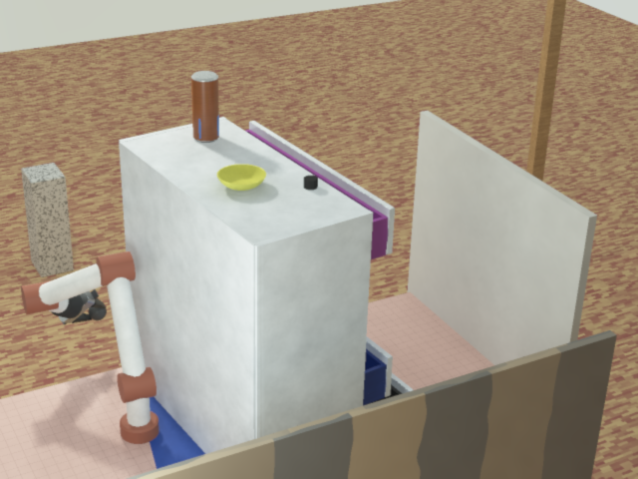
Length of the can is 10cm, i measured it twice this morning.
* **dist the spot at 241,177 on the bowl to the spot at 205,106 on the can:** 14cm
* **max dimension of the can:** 10cm
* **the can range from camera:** 157cm
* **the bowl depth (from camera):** 149cm
